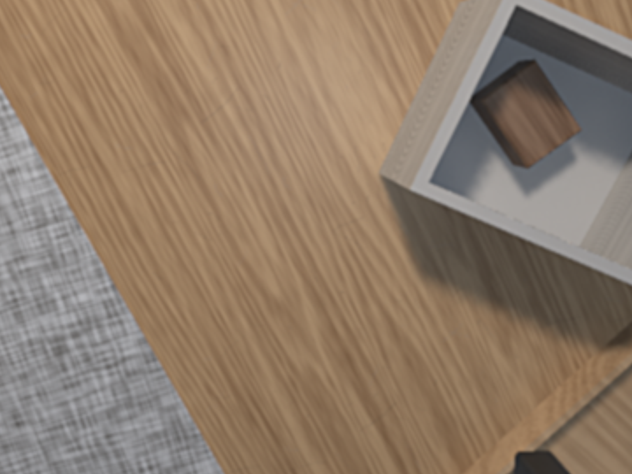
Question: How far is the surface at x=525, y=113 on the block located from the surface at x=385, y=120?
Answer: Just about 0.079 m.

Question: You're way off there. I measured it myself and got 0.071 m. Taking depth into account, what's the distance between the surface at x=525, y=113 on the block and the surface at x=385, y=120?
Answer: I'll go with the given 0.071 m.

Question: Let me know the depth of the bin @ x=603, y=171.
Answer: The depth is 0.352 m.

